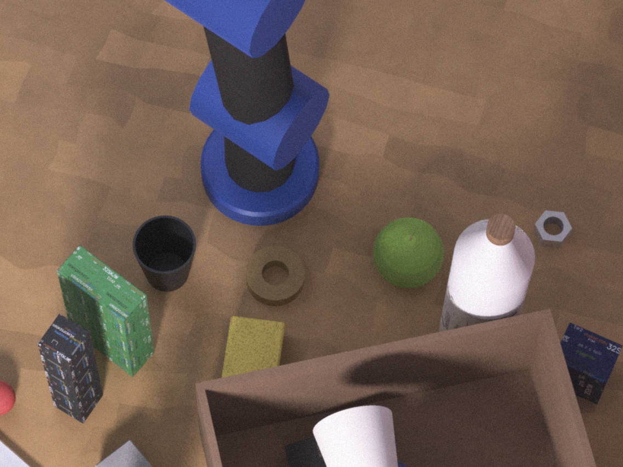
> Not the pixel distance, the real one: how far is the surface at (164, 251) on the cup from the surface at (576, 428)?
Around 0.56 metres
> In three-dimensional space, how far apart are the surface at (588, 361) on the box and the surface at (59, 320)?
Around 0.61 metres
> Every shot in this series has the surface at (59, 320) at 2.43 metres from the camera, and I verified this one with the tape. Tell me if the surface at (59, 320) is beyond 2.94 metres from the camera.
No
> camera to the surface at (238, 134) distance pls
Around 2.53 metres
